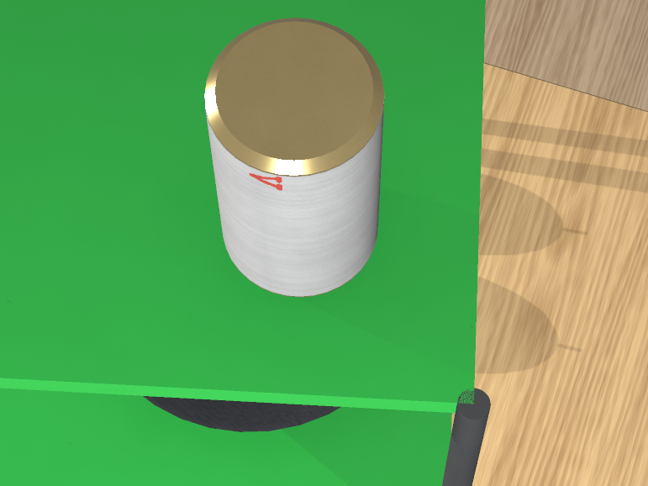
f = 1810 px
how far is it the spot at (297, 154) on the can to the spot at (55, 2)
217 millimetres
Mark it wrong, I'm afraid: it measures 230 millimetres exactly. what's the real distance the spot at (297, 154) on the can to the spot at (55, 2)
230 millimetres
